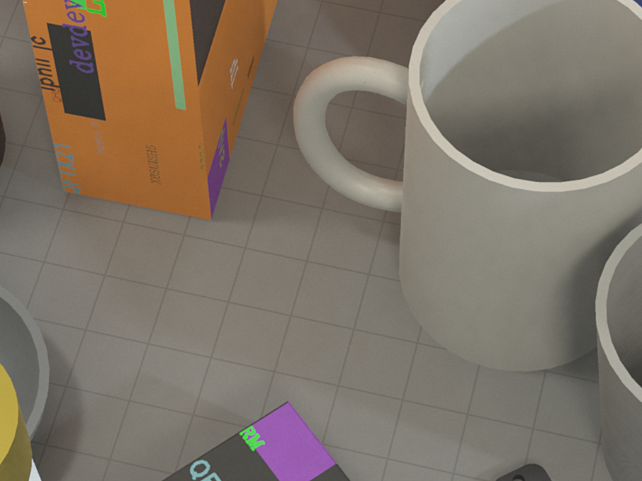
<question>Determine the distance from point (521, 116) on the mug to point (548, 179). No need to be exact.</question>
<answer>3 cm</answer>
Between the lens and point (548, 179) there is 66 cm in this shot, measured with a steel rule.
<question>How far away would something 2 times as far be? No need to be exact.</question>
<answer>132 cm</answer>
